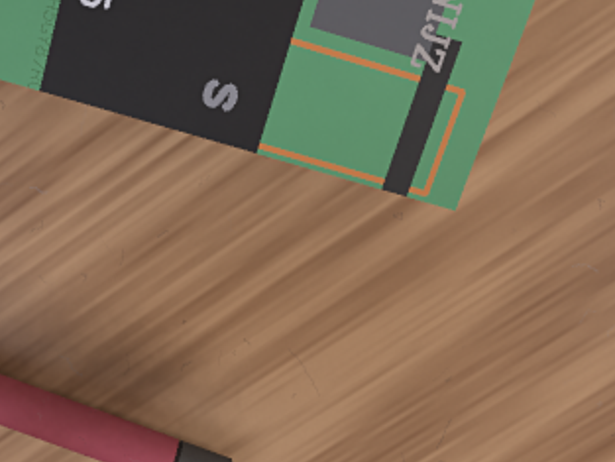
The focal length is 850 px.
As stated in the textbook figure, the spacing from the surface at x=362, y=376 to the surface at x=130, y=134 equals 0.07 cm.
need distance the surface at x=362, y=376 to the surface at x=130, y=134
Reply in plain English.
0.07 cm can't be right. It looks like about 0.07 m.
